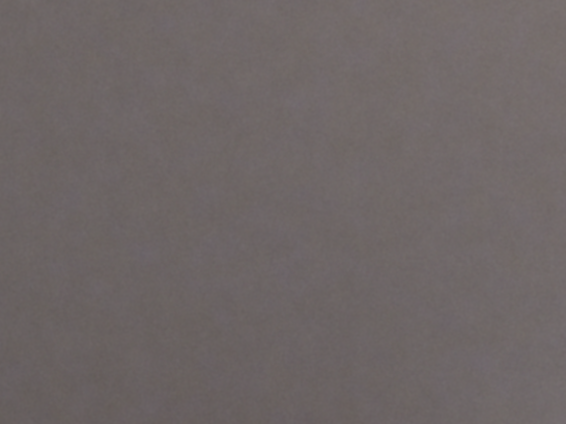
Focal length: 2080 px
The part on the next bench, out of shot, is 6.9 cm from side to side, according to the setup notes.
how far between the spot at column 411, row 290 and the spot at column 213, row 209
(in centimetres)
My estimate is 7 cm.
